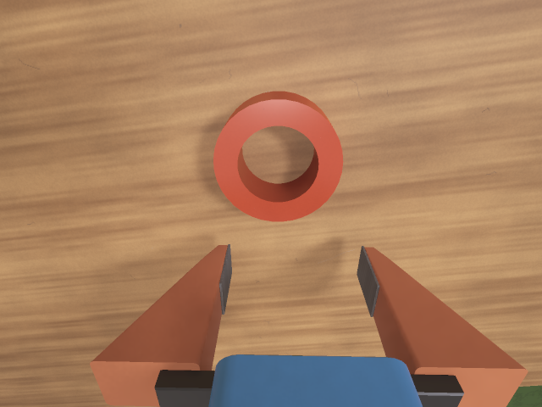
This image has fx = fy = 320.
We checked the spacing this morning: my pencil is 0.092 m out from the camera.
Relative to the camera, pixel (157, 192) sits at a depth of 0.153 m.
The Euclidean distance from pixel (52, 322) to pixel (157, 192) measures 0.121 m.
